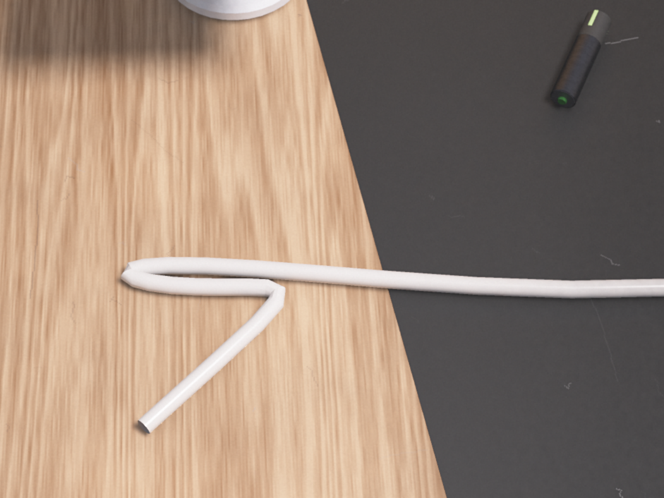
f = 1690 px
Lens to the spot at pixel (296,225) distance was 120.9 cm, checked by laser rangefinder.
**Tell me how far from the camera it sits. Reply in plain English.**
That's given as 120.9 cm.

